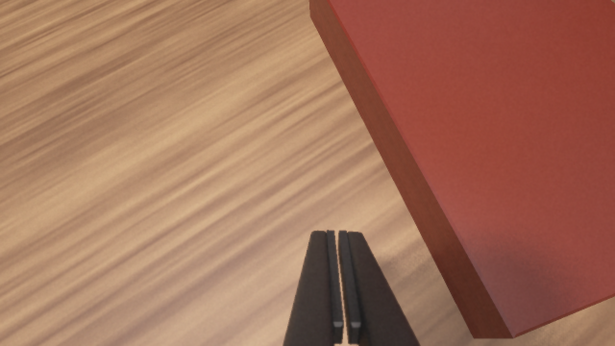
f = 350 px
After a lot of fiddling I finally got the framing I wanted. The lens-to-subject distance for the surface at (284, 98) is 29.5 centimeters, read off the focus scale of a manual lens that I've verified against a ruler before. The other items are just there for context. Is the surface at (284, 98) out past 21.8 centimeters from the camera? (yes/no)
Yes

